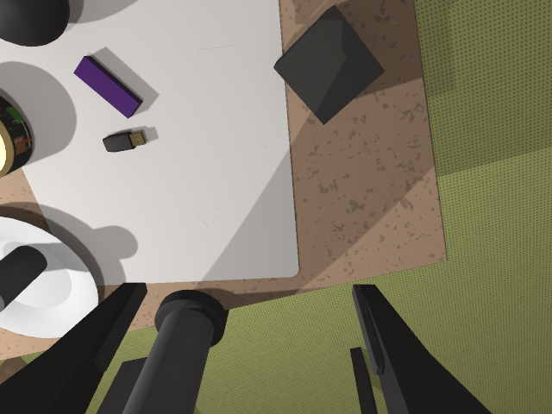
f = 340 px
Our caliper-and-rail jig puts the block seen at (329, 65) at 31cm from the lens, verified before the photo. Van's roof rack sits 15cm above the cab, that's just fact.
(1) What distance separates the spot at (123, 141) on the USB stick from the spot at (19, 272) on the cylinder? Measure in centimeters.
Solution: 24.5
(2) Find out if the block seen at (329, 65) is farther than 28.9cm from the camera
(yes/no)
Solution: Yes.
